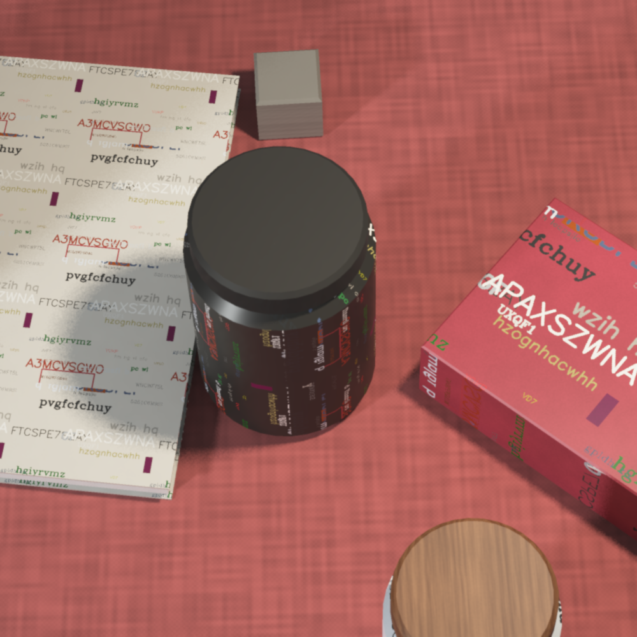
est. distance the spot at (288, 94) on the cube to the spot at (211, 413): 150 mm
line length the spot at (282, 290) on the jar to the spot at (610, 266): 164 mm
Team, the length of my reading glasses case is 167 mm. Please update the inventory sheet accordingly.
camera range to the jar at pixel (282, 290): 738 mm
